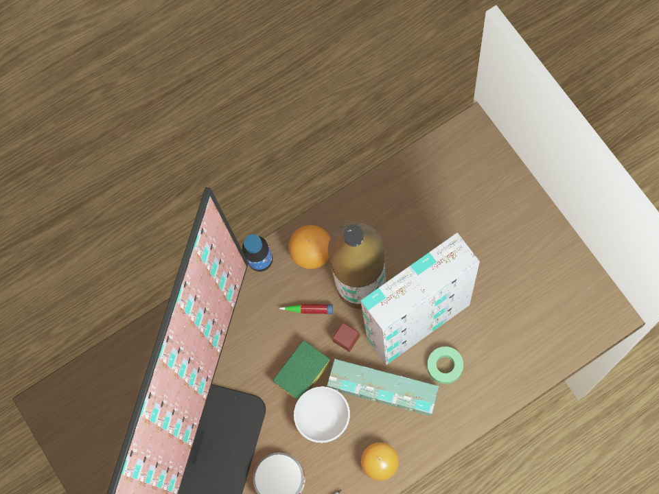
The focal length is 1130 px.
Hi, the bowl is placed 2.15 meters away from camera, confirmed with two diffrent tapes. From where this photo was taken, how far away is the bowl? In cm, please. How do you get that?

Distance from the camera ≈ 215.0 cm (your figure)
There's nothing to calculate: the depth is 215.0 cm.
